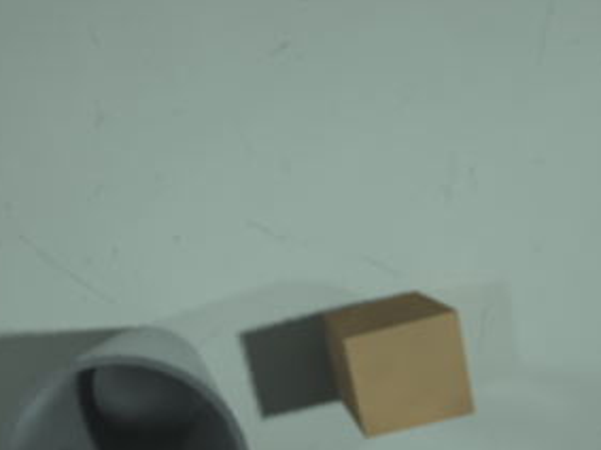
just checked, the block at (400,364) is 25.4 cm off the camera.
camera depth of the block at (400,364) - 25.4 cm
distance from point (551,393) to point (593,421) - 2.9 cm
